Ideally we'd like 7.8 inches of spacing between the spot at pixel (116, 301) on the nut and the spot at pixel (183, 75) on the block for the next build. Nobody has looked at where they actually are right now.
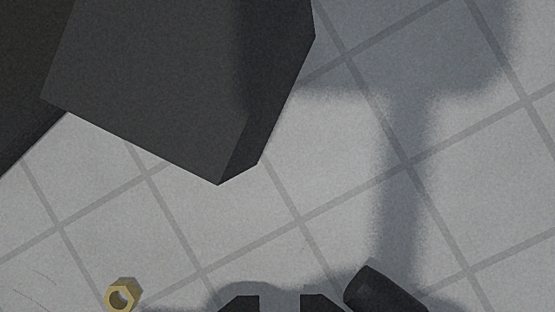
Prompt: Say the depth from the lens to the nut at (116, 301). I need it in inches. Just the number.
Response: 5

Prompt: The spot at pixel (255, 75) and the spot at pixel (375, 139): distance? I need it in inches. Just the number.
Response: 2.1

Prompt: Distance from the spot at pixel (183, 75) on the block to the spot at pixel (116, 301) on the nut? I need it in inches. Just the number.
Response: 3.5

